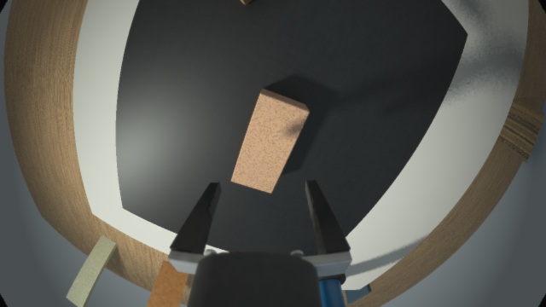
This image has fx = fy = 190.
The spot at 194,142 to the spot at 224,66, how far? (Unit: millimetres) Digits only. 88
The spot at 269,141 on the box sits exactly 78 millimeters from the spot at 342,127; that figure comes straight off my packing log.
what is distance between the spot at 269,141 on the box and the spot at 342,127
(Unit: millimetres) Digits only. 78
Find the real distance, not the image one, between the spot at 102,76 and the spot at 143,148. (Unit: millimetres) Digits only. 107
